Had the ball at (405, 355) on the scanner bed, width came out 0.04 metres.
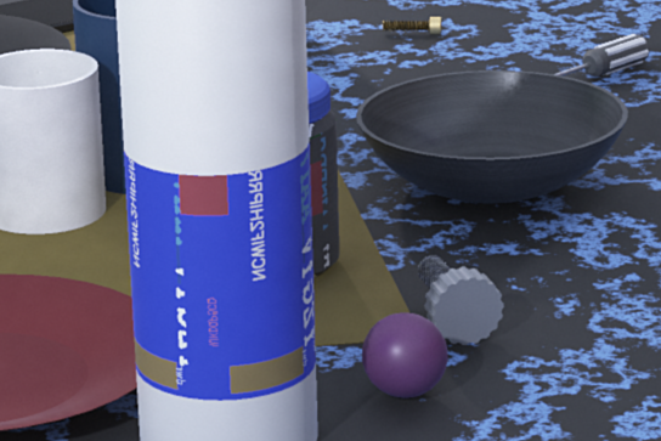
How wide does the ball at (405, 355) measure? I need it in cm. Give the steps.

Real span = 4.0 cm (from the question)
So the width is 4.0 cm.
